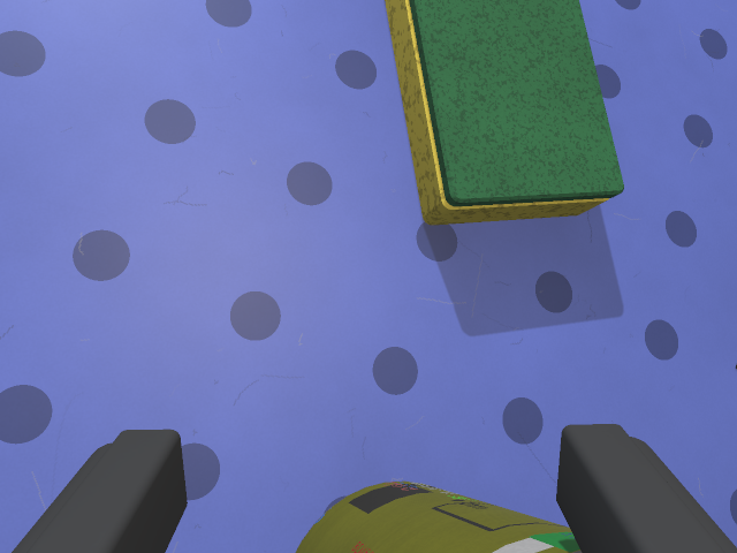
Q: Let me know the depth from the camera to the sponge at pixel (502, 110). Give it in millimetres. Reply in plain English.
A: Roughly 204 millimetres from the viewpoint.
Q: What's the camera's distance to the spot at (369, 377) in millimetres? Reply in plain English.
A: It's 198 millimetres away.
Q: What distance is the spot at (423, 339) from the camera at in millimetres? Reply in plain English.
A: It's 207 millimetres away.
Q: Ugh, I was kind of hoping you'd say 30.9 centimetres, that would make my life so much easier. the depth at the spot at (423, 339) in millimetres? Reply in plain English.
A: The depth is 207 millimetres.
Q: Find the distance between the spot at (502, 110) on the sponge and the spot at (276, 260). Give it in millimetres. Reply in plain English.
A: I get 94 millimetres.
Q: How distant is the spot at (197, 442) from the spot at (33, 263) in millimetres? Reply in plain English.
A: It's about 73 millimetres.
